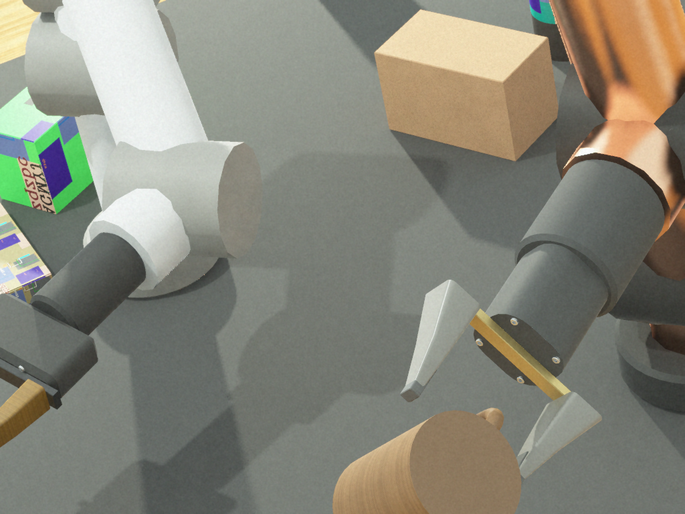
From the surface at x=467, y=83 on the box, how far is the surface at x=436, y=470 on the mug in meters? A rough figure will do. ~0.8 m
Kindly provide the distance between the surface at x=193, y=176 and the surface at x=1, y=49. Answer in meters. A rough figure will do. approx 2 m
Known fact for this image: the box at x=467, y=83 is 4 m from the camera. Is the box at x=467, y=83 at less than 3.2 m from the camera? No.
